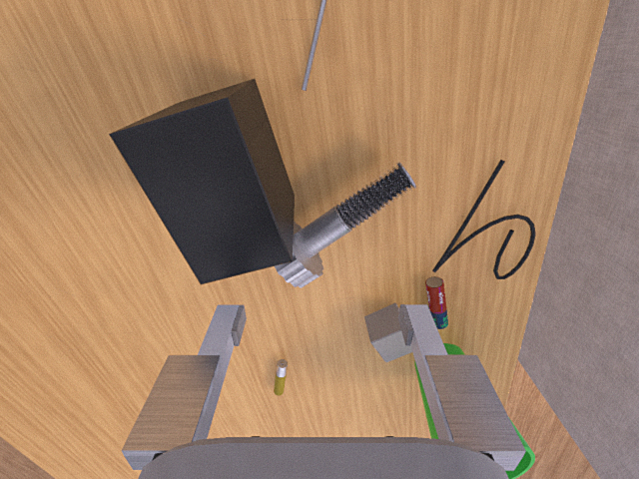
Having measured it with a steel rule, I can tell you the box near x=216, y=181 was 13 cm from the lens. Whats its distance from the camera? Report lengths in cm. 13
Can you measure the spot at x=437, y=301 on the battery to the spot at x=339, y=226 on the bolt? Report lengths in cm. 12.2
